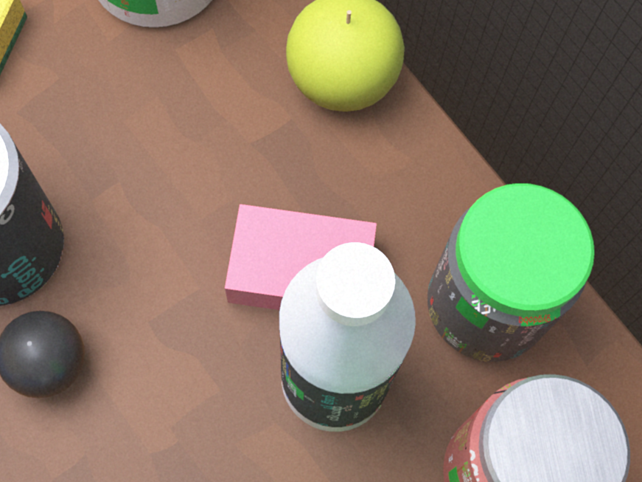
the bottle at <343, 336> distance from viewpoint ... 39 cm.
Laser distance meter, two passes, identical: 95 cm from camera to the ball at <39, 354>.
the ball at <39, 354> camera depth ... 95 cm.
